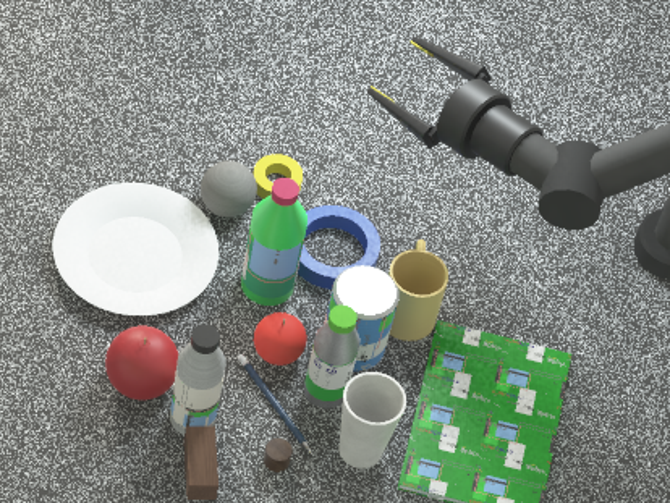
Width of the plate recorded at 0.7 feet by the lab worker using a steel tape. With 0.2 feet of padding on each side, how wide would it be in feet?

That comes to 1.1 feet.

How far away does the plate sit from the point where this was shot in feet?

9.7 feet.

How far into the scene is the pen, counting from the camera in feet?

It's 9.3 feet away.

